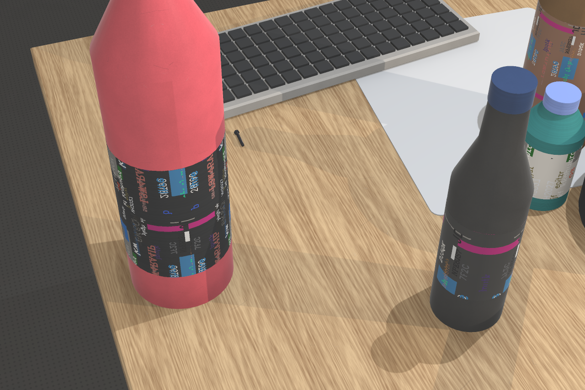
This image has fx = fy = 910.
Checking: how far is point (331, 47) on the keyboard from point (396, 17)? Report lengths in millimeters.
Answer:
The segment joining point (331, 47) on the keyboard and point (396, 17) has a length of 96 mm.
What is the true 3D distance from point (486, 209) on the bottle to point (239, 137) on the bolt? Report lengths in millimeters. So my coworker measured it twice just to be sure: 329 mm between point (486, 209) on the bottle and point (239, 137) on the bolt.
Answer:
As the crow flies, point (486, 209) on the bottle to point (239, 137) on the bolt is 329 mm.
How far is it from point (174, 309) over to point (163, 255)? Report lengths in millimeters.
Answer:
A straight line from point (174, 309) to point (163, 255) would be 66 mm long.
